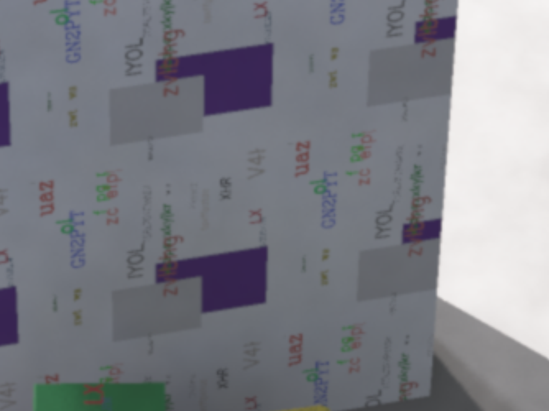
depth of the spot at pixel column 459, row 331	117 centimeters
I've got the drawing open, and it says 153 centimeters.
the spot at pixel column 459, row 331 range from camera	153 centimeters
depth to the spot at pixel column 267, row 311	143 centimeters
